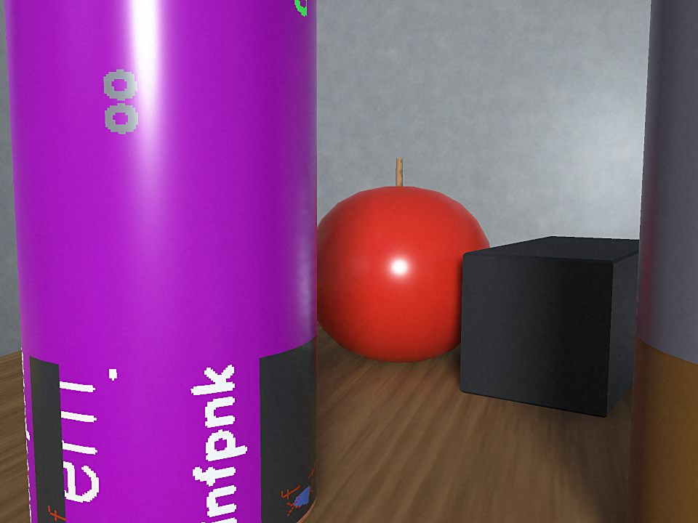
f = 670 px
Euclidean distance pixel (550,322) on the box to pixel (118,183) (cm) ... 13.5
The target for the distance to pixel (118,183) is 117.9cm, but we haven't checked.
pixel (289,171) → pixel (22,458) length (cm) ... 10.3
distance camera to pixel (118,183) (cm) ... 9.7
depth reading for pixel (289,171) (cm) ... 11
